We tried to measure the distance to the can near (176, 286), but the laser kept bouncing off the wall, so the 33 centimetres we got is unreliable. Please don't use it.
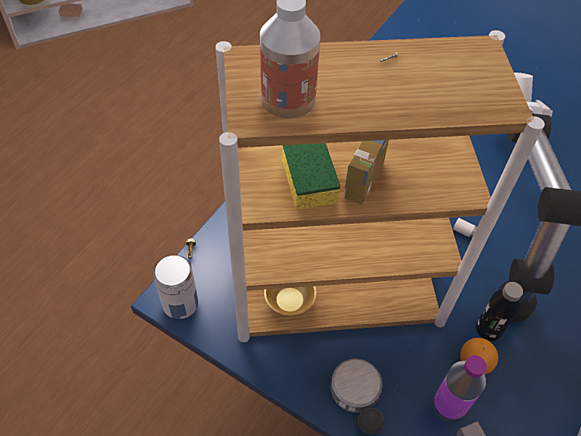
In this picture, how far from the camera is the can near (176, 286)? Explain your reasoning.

Physical size ≈ 6.2 cm
Opposite edges: (158, 292), (194, 281)
Size in pixels = √((194 - 158)² + (292 - 281)²) = 38 px
Focal length ≈ 630 px
Distance = focal length × physical size / size in pixels = 630 × 6.2 / 38 = 102.8 cm
